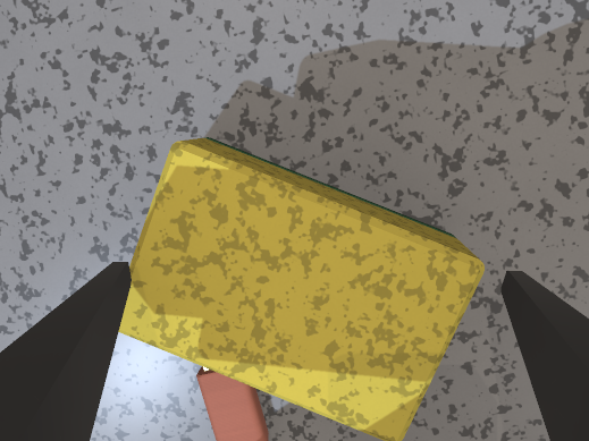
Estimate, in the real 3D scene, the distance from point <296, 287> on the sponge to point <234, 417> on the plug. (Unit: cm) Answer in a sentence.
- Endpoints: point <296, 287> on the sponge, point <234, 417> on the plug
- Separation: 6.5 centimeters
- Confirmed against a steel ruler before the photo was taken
The vector from point <296, 287> on the sponge to point <234, 417> on the plug has a length of 6.5 centimeters.

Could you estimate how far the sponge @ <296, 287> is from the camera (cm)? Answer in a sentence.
The camera sees the sponge @ <296, 287> at a depth of 14.5 centimeters.

